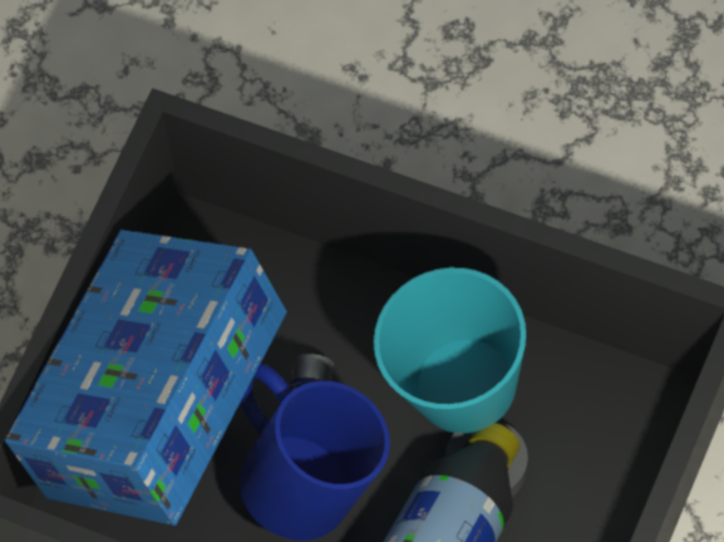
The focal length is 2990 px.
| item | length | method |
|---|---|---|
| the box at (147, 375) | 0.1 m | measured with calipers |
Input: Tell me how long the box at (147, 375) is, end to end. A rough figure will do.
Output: 0.1 m
